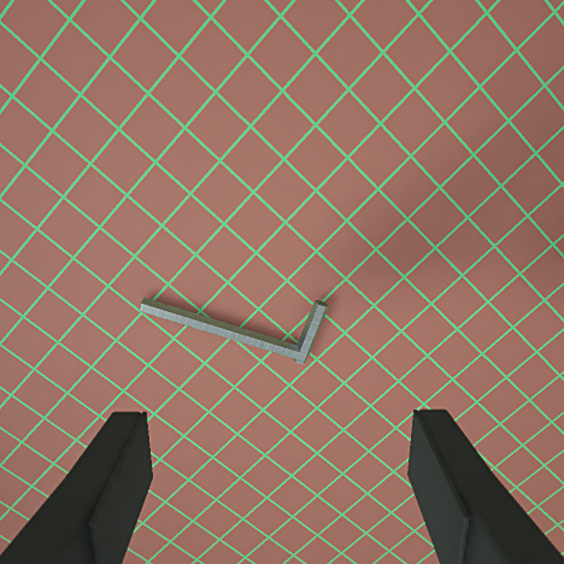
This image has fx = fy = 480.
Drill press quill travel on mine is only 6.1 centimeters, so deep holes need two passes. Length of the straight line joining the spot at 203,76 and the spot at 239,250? 5.9 centimeters
